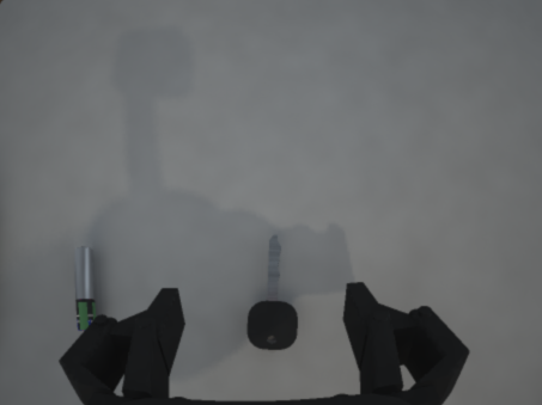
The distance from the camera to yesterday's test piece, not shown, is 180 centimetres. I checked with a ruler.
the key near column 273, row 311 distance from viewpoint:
15.2 centimetres
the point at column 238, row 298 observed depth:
15.8 centimetres
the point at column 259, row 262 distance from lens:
16.3 centimetres
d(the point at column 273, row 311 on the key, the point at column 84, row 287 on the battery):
9.6 centimetres
